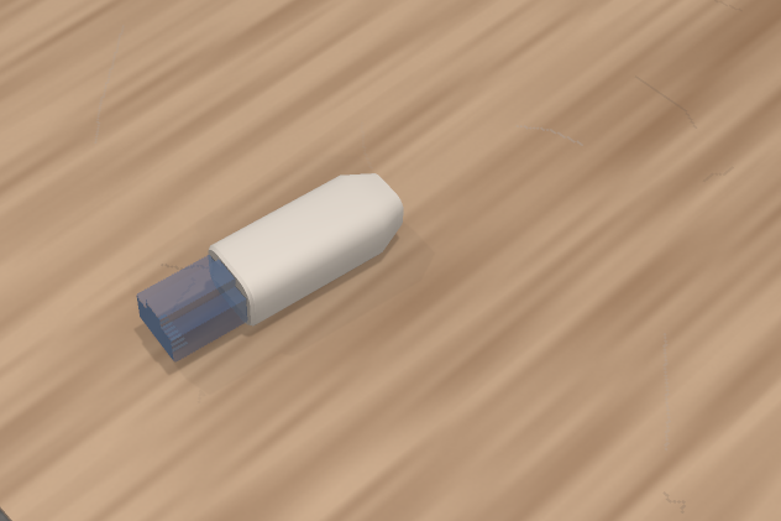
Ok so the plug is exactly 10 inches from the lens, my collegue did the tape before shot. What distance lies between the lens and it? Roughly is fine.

10 inches

